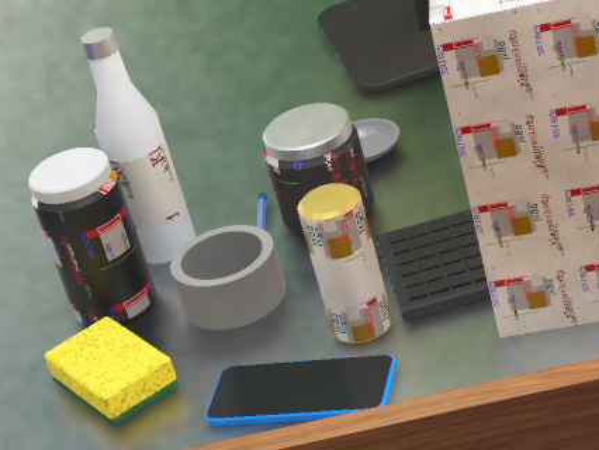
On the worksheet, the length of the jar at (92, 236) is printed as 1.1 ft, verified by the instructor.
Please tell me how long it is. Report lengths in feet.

1.1 ft

